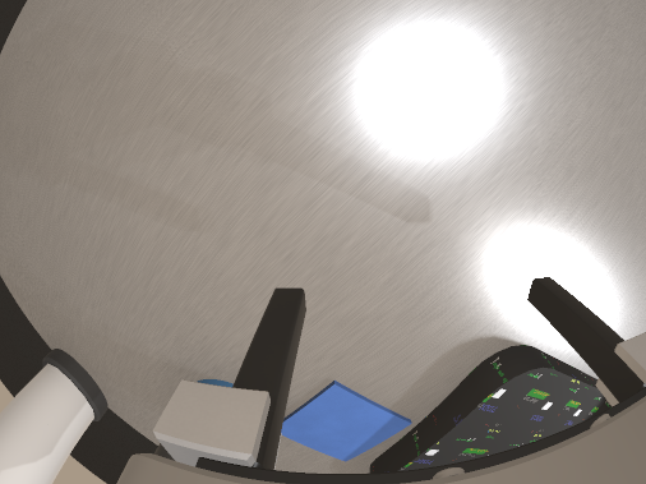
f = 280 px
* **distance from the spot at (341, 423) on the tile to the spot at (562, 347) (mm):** 184
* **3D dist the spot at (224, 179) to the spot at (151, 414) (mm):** 234
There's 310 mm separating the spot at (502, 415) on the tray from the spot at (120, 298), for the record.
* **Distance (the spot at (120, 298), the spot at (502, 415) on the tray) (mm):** 310
